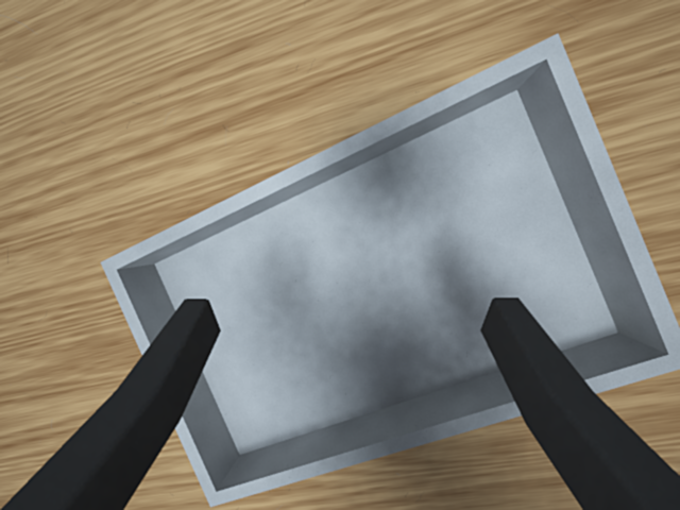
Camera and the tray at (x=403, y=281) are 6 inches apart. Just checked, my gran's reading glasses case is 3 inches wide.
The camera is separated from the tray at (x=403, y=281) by 6 inches.
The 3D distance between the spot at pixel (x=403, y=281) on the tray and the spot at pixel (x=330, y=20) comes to 5 inches.
